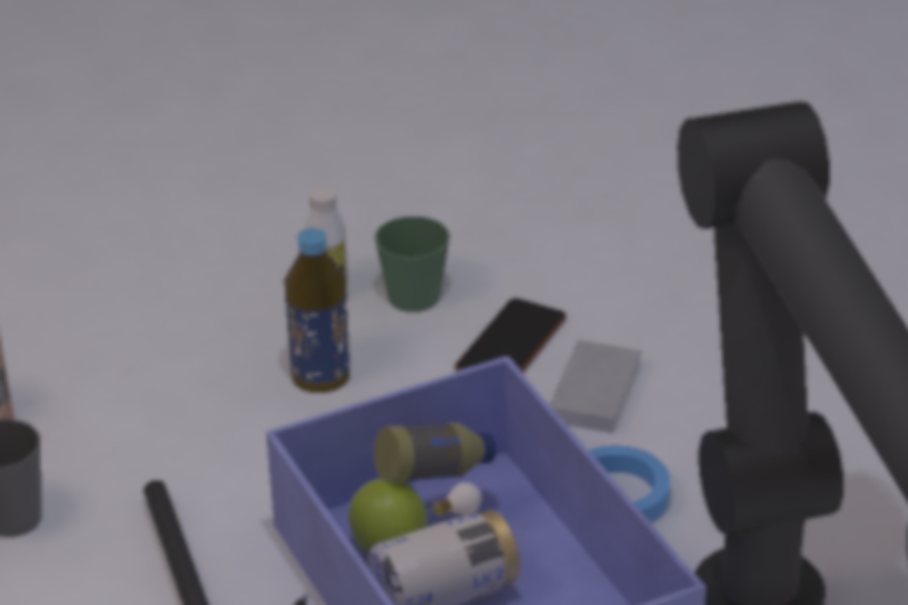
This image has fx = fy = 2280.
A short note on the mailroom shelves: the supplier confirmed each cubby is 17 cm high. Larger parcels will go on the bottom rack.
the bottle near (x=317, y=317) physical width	6 cm
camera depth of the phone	248 cm
